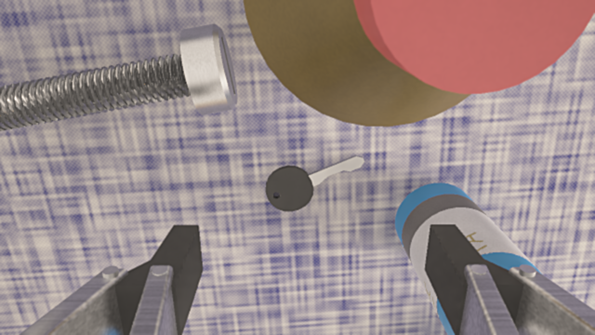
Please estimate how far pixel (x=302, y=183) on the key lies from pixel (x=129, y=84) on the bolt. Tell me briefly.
My estimate is 99 millimetres.

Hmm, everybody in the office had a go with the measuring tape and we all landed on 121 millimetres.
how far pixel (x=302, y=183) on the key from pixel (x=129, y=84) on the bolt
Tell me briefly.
I get 121 millimetres.

